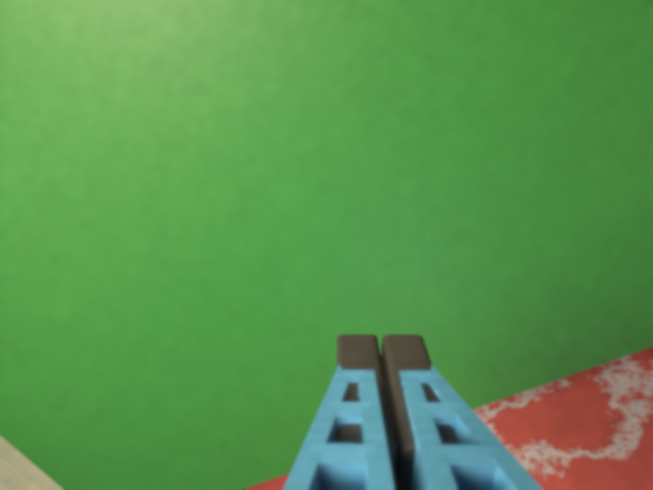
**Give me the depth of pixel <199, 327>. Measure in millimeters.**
Roughly 331 millimeters.

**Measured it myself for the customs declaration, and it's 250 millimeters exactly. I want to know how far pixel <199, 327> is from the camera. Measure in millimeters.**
The camera is 250 millimeters from pixel <199, 327>.

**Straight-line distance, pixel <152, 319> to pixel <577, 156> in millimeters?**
Straight line: 262 millimeters.

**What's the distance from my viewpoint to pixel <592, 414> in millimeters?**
402 millimeters.

